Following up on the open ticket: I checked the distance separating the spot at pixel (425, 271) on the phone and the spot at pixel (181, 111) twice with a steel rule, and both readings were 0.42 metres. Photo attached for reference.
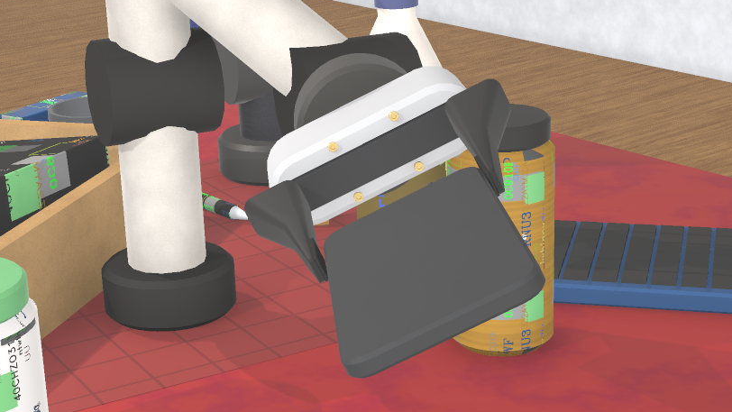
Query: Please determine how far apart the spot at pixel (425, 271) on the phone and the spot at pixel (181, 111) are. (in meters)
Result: 0.42
